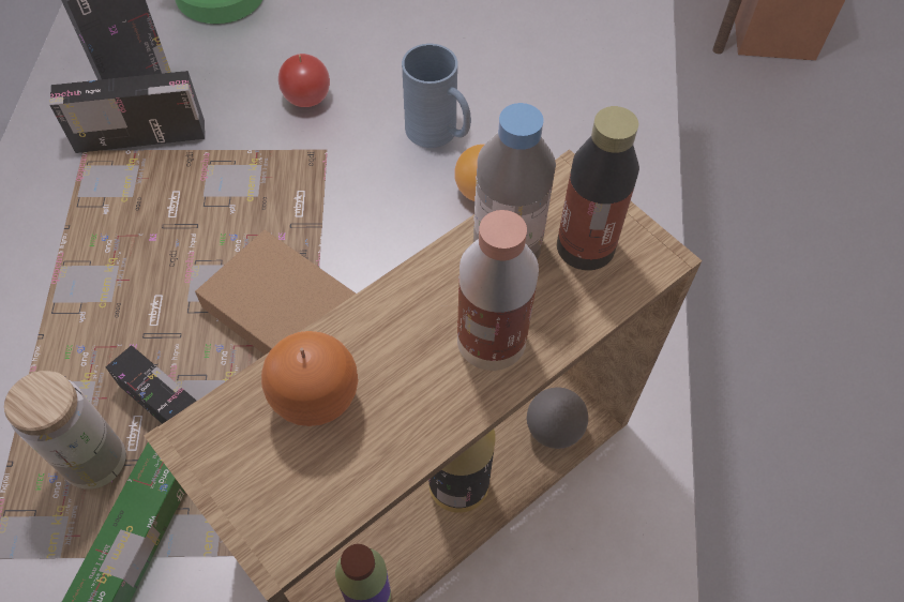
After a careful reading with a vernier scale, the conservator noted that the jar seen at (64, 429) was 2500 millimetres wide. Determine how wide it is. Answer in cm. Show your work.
2500 millimetres can't be right, so I'll go by the picture.
Depth: about 83.3 cm
Edge pixels: (40, 455), (91, 404)
Span in the image = sqrt((91 - 40)^2 + (455 - 404)^2) = 72 px
Focal length: about 850 px
Real span = depth * span in the image / focal length = 83.3 * 72 / 850 = 7.1 cm
